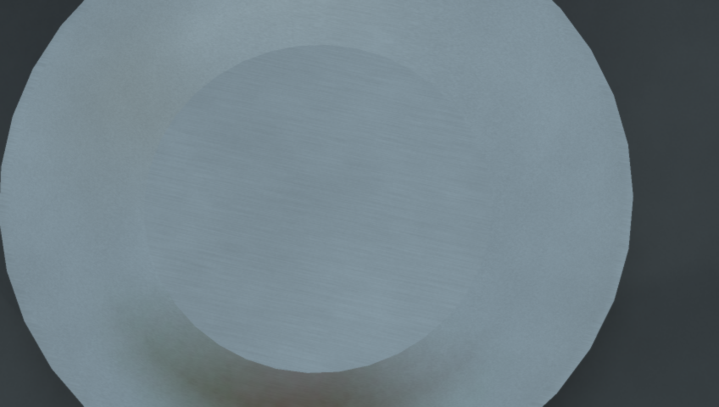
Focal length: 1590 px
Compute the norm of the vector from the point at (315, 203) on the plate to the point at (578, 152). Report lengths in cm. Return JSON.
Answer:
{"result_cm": 8.7}
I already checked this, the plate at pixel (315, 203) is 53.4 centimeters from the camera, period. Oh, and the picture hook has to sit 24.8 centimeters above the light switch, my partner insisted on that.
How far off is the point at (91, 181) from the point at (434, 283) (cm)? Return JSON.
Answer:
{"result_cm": 11.9}
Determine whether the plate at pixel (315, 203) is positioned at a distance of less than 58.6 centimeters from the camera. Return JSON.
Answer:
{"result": true}
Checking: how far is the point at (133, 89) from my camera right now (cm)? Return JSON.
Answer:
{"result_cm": 54.1}
